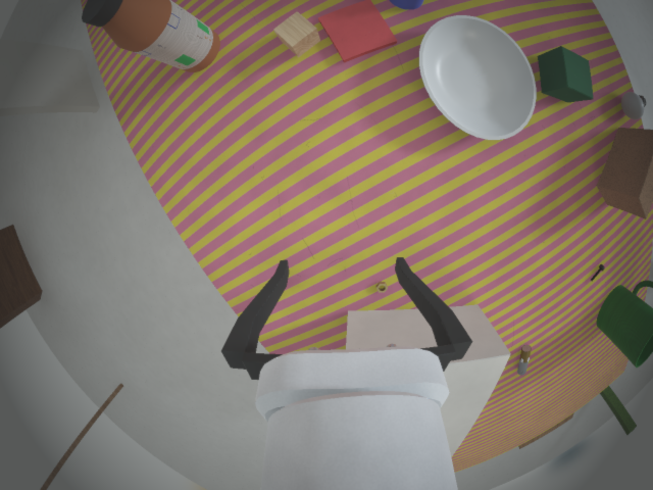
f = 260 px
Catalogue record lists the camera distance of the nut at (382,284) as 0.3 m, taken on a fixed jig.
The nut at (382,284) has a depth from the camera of 0.3 m.
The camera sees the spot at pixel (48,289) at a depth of 1.68 m.
